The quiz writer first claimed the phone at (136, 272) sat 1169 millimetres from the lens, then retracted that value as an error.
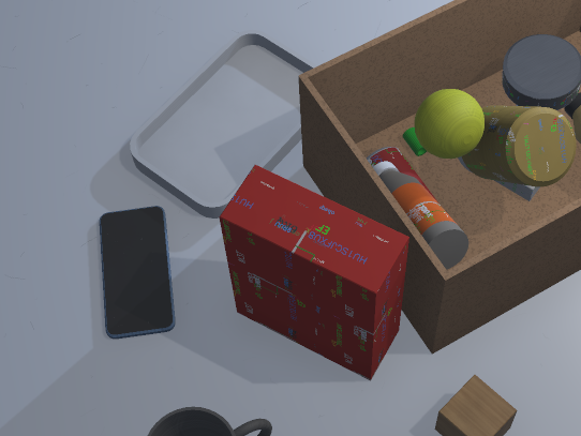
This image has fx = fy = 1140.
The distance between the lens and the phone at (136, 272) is 1203 millimetres.
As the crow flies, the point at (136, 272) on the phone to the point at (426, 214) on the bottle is 320 millimetres.
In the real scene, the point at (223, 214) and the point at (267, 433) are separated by 216 millimetres, point to point.
